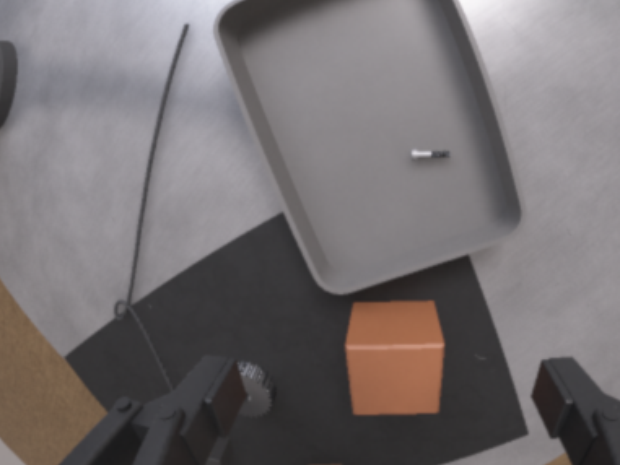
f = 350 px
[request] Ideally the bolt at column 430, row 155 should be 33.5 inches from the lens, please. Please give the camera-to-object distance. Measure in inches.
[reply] 6.8 inches.
